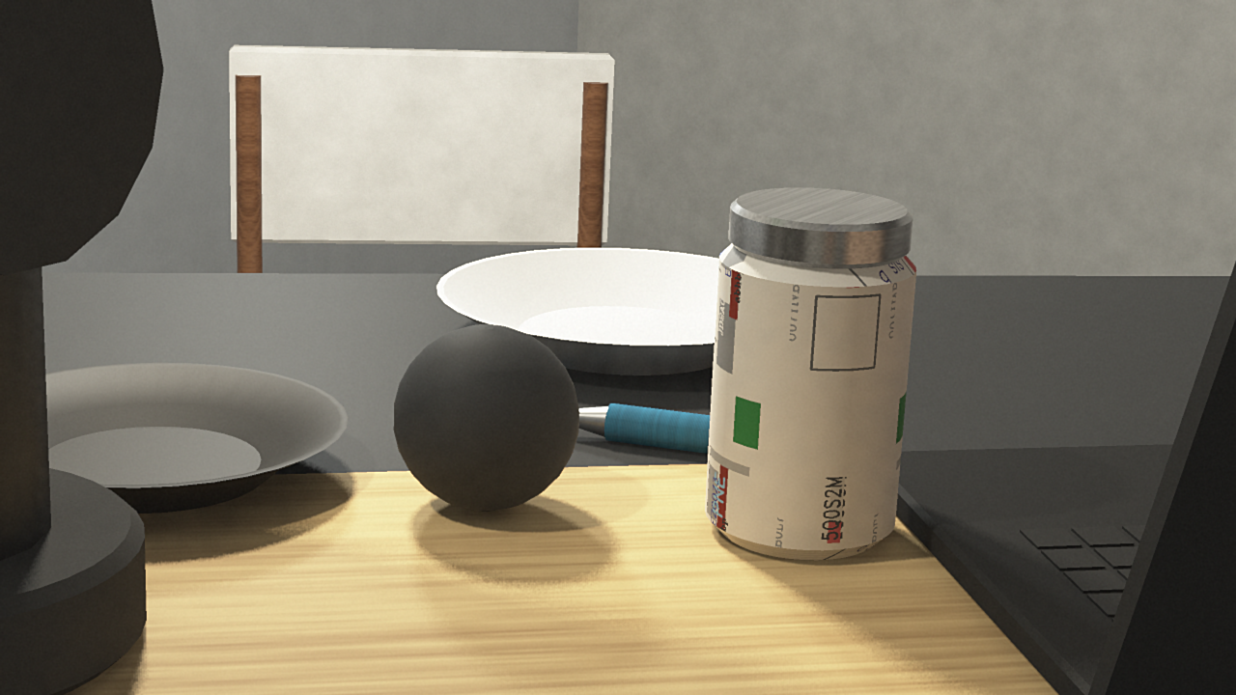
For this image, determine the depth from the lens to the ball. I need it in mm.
It's roughly 707 mm from the lens.

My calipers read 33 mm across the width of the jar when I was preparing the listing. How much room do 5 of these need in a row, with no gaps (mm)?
Going by the figure you gave, it's 165 mm.

